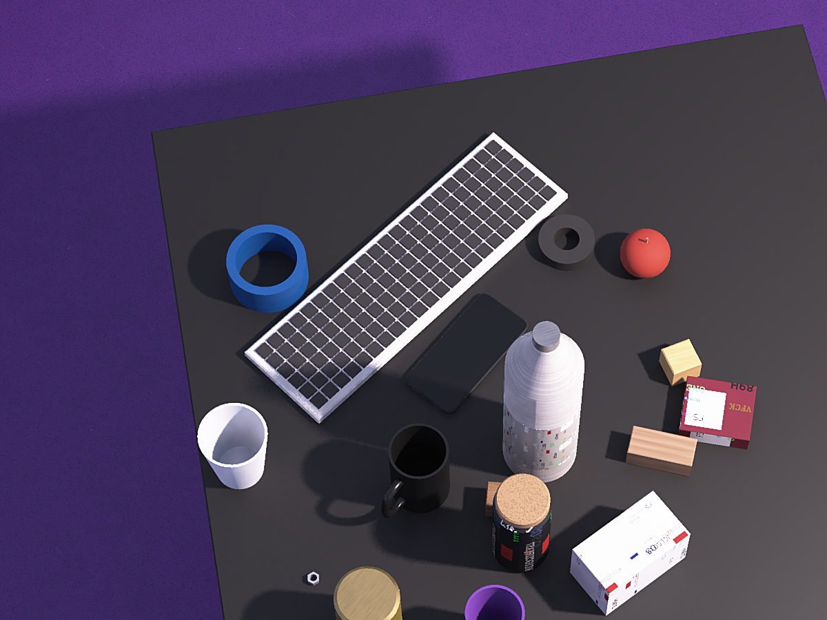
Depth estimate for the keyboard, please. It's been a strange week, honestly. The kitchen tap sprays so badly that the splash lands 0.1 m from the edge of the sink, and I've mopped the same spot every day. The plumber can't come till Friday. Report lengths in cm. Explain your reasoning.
True size ≈ 43.3 cm
Endpoints: (281, 388), (529, 162)
Apparent size = √((529 - 281)² + (388 - 162)²) = 336 px
Focal length ≈ 2320 px
Depth = focal length · true size / apparent size = 2320 · 43.3 / 336 = 299.0 cm
